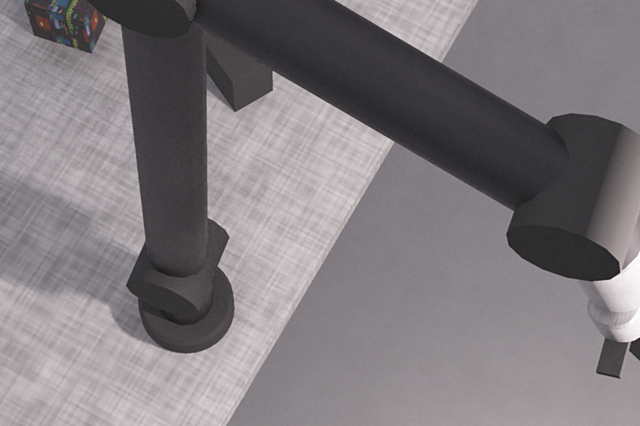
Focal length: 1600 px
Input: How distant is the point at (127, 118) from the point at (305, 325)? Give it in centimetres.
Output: 72.4 centimetres.
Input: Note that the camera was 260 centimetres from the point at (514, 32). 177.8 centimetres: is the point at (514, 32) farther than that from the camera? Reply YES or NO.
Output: YES.
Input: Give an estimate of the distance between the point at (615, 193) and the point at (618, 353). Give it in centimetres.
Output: 21.2 centimetres.
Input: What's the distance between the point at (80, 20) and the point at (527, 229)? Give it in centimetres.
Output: 85.6 centimetres.
